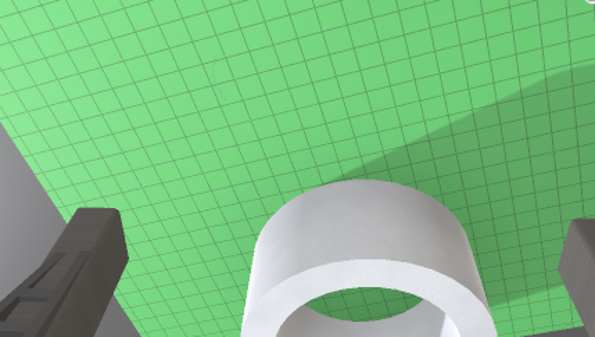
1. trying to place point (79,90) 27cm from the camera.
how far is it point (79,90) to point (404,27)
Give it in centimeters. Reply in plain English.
The Euclidean distance from point (79,90) to point (404,27) measures 13.1cm.
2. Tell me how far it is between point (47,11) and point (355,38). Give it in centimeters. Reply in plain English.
Taking depth into account, point (47,11) and point (355,38) are 11.6cm apart.
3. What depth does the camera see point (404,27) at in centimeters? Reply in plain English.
Along the camera's viewing axis, point (404,27) is 20.4cm out.
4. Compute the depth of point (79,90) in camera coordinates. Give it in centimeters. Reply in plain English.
In camera coordinates, point (79,90) has a depth of 22.7cm.
